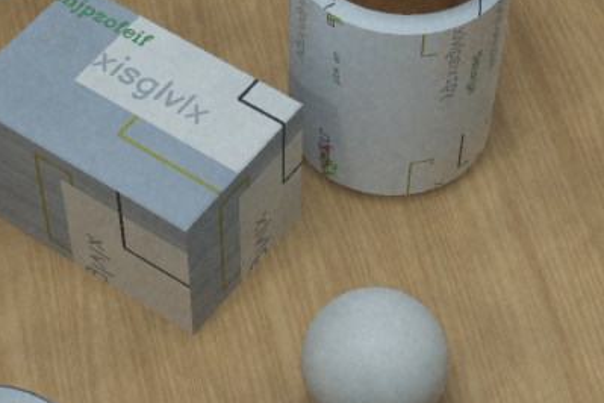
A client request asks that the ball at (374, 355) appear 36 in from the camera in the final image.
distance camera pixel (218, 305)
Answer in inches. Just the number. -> 28
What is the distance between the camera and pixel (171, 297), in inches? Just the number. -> 27
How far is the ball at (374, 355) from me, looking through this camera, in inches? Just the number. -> 25
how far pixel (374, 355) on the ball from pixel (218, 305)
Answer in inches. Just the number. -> 4
